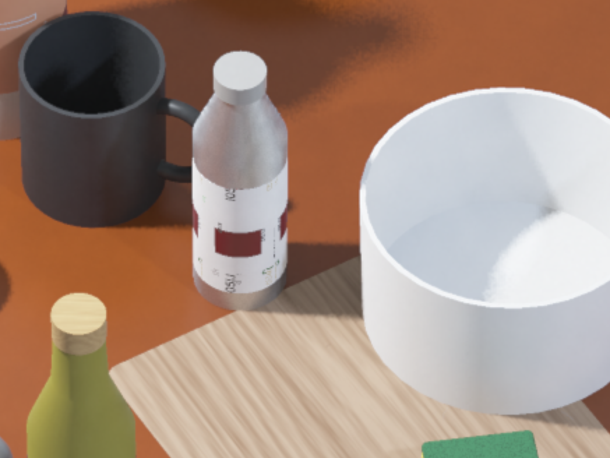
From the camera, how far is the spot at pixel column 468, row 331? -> 4.9 metres
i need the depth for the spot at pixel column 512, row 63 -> 5.1 metres
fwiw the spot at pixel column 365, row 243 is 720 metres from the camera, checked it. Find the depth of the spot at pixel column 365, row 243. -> It looks closer to 4.9 metres, so I'd double-check that 720 metres.
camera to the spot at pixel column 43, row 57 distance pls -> 5 metres
